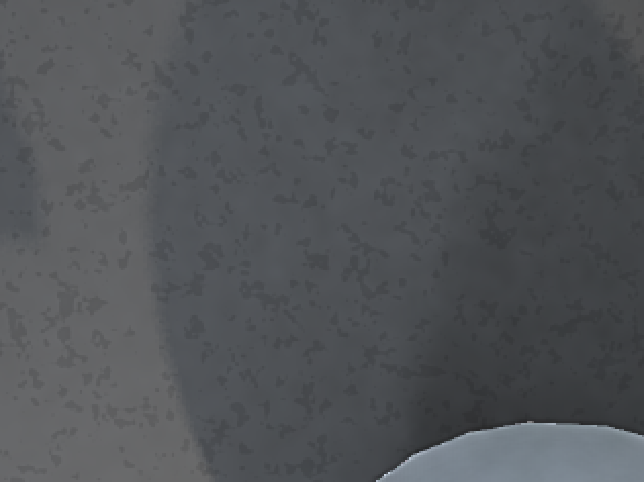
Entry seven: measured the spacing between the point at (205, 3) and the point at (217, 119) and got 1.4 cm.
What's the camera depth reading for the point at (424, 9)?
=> 15.8 cm.
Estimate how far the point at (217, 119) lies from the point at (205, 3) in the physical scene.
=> 1.4 cm.
